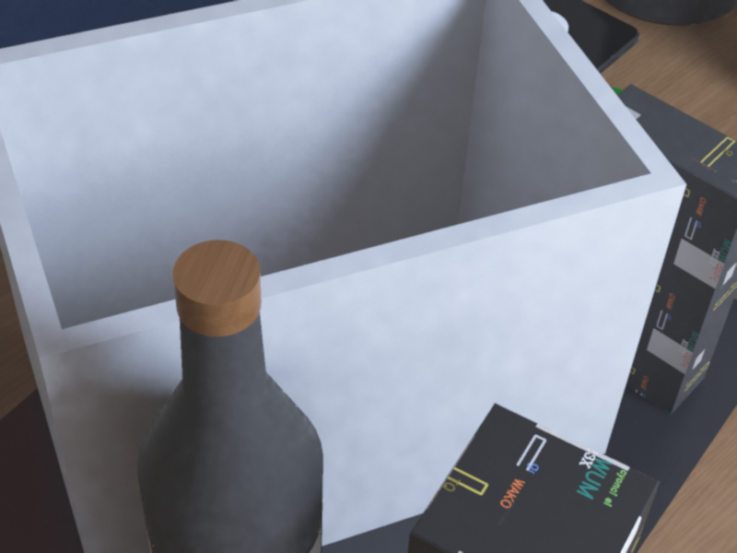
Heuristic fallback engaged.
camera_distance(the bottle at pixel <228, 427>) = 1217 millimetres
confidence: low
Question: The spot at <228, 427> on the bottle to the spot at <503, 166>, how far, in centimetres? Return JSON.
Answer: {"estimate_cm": 33.5}

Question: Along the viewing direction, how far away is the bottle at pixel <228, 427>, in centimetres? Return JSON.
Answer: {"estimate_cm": 48.7}

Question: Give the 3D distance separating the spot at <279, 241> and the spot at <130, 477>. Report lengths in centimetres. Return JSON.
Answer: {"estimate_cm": 24.5}

